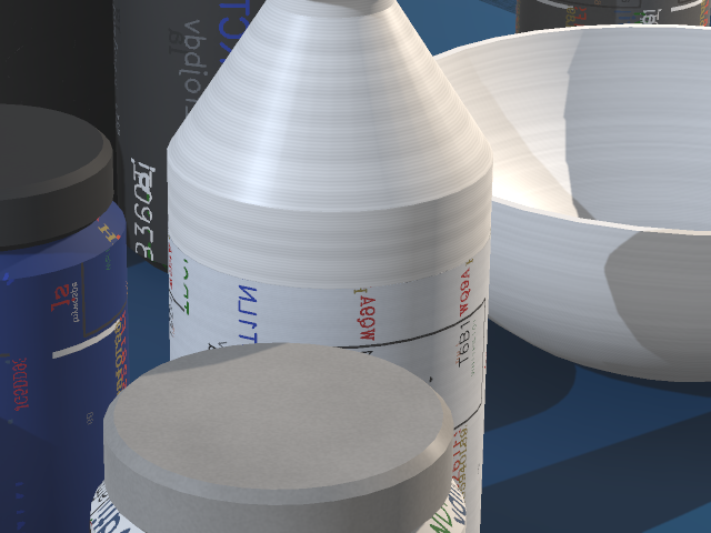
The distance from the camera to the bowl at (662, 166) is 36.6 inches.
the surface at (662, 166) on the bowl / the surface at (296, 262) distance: 14.2 inches
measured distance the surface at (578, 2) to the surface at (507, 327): 8.2 inches
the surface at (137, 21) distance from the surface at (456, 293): 11.2 inches
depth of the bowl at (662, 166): 36.6 inches
